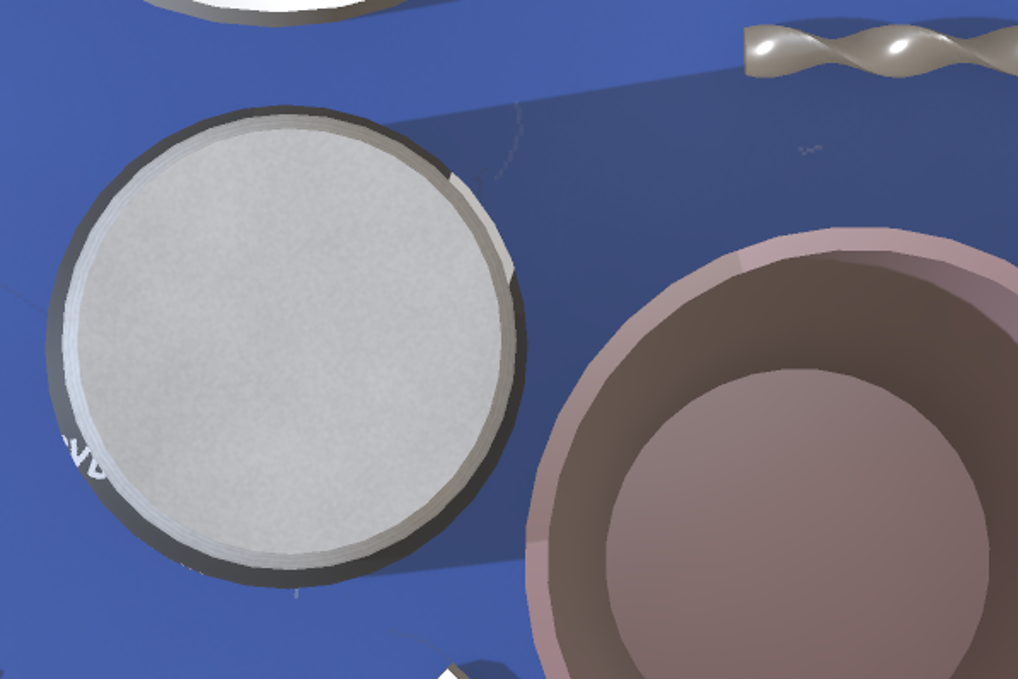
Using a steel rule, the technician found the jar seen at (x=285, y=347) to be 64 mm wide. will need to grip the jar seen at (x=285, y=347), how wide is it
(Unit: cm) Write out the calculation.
Real size ≈ 6.4 cm, as given
No estimate is needed, so the answer is 6.4 cm.
